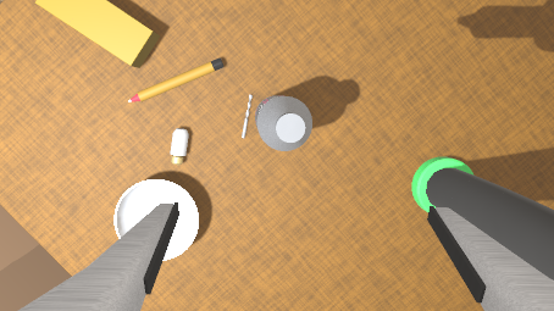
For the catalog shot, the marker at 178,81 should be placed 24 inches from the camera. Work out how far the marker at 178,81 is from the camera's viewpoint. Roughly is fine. 21 inches
